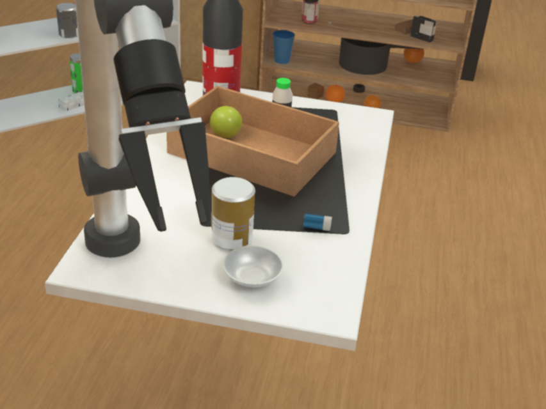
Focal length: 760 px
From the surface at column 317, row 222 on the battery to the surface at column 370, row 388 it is 0.67 m.
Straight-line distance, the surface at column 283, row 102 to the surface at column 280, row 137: 0.08 m.
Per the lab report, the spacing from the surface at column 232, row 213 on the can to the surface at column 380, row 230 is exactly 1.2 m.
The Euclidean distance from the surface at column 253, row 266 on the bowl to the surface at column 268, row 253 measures 0.03 m.
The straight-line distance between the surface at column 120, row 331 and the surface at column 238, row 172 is 0.69 m.
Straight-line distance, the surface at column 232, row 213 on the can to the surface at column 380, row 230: 1.2 m.
